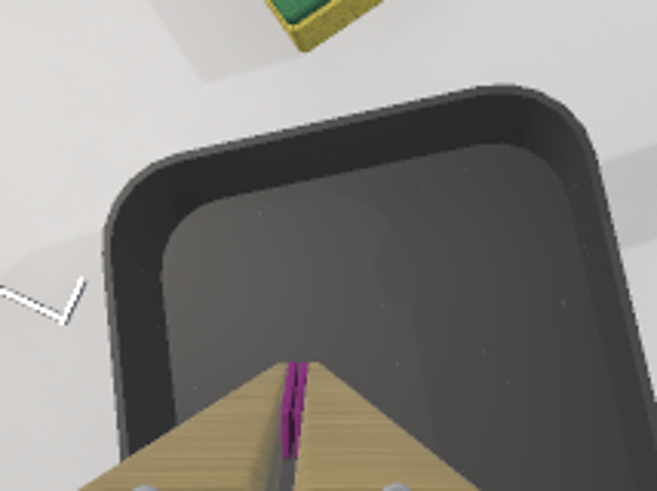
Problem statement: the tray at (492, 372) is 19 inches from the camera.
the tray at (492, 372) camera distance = 19 inches
